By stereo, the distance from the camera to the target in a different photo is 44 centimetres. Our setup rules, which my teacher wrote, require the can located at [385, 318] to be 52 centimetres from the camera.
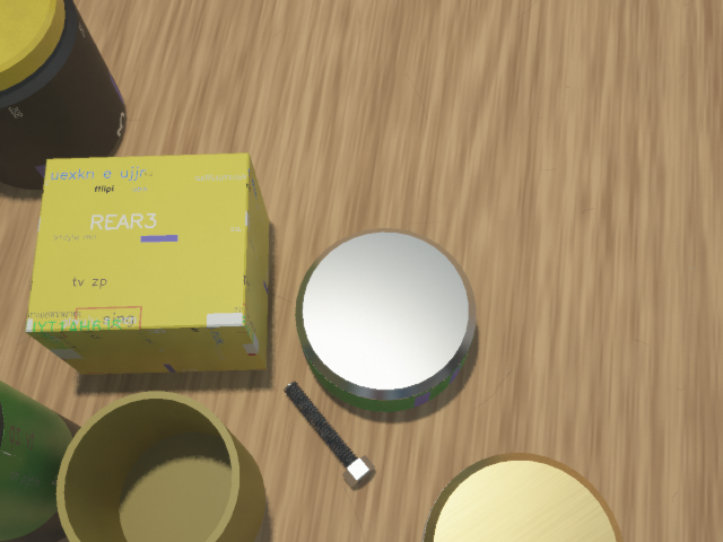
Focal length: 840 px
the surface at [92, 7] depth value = 50.1 centimetres
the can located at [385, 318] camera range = 39.1 centimetres
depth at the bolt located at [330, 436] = 39.8 centimetres
